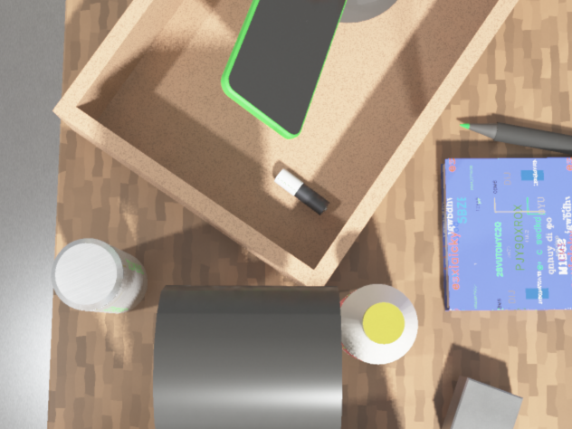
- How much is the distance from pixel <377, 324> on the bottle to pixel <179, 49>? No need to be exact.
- 13 inches
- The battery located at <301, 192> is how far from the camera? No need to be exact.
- 32 inches
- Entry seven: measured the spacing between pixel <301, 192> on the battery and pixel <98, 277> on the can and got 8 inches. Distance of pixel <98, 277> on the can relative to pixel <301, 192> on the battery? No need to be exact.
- 8 inches
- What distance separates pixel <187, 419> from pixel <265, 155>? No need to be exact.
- 13 inches
